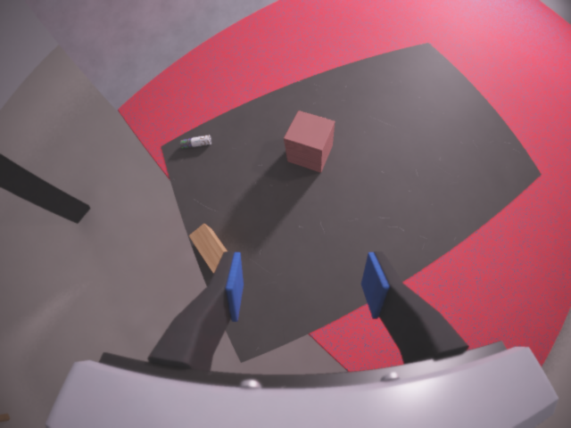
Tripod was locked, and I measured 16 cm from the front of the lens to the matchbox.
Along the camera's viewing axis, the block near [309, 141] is 32 cm out.
